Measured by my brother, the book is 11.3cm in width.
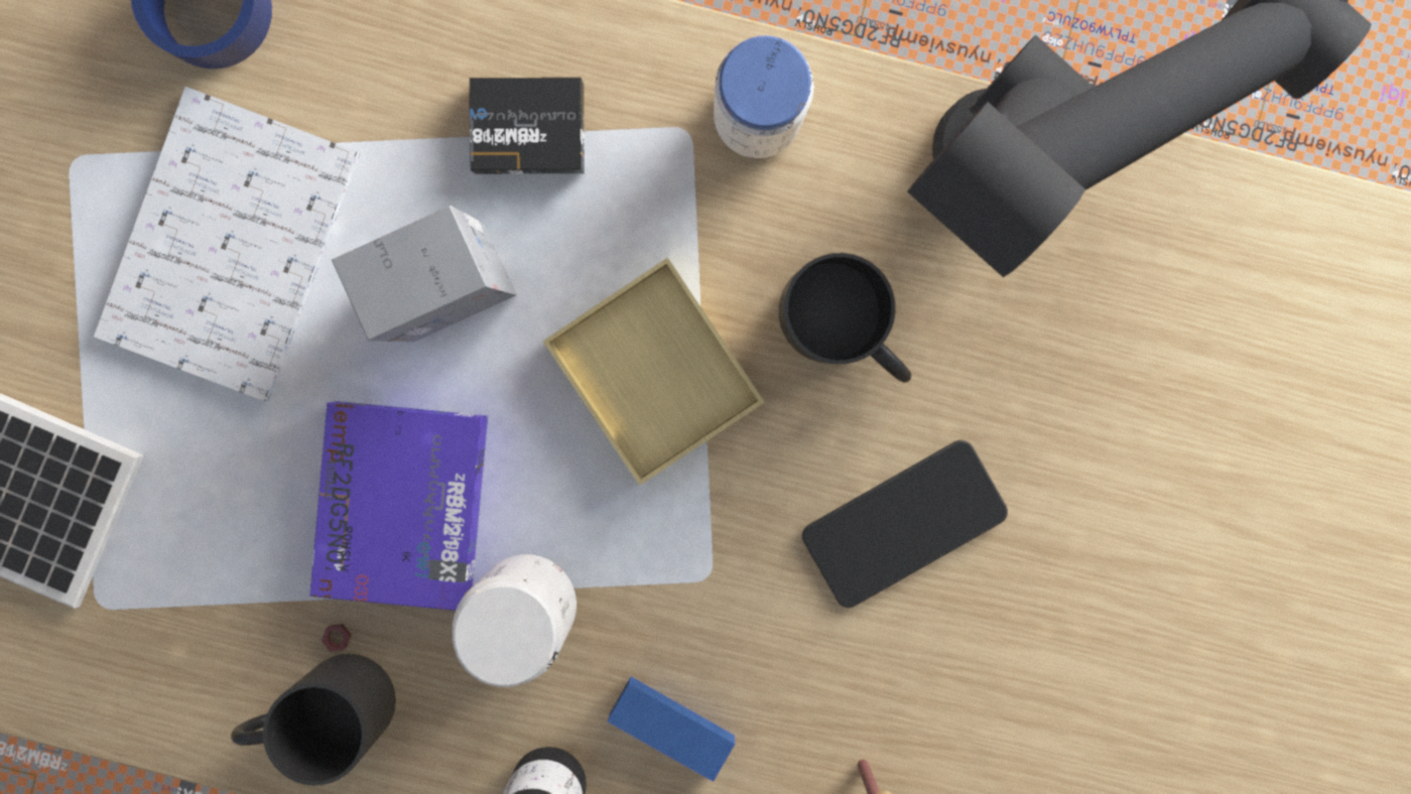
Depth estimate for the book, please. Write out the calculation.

Real size ≈ 11.3 cm (given)
Edges: (139, 212), (313, 276)
Size in pixels = √((313 - 139)² + (276 - 212)²) = 185 px
Focal length ≈ 1530 px
Distance from the camera = focal length · real size / size in pixels = 1530 · 11.3 / 185 = 93.5 cm
